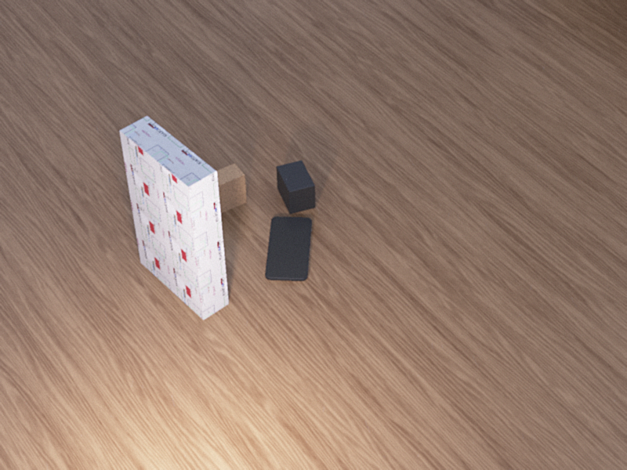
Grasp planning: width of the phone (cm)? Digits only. 8
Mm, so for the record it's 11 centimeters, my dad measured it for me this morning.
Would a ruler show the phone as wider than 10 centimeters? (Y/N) Y
